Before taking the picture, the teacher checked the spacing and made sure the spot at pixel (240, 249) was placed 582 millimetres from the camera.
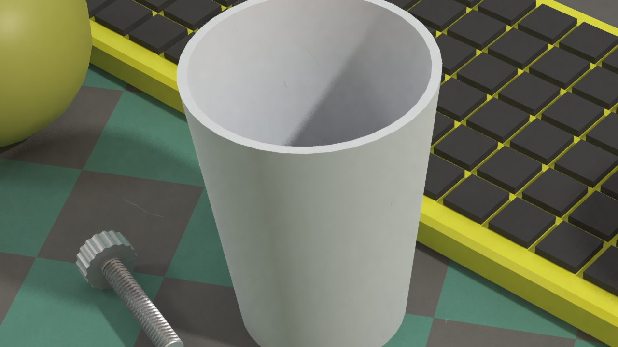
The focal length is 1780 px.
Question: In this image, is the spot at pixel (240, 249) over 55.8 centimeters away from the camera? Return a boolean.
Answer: true

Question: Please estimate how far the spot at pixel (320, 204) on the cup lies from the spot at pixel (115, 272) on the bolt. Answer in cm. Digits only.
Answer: 11.3

